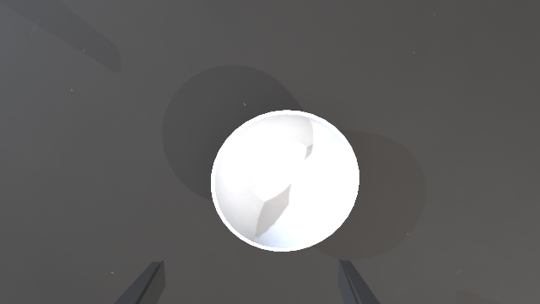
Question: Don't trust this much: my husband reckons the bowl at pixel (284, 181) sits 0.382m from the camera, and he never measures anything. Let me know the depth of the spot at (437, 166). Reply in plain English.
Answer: Looks like 0.305m.

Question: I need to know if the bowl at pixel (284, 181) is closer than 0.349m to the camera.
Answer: yes

